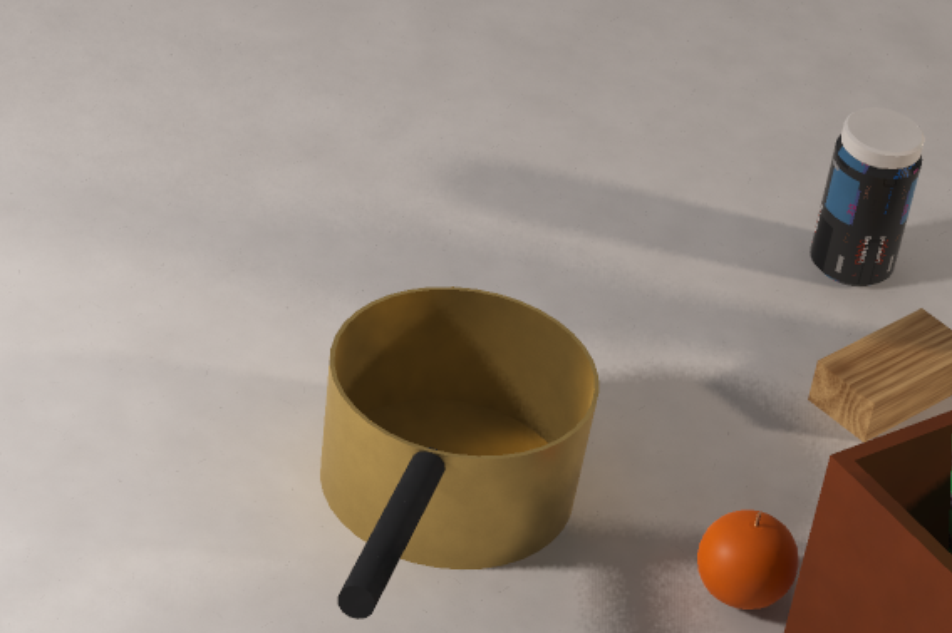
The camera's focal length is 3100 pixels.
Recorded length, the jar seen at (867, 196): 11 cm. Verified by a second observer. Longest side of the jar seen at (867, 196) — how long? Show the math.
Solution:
True size ≈ 11.0 cm (from the question)
There's nothing to calculate: the length is 11.0 cm.
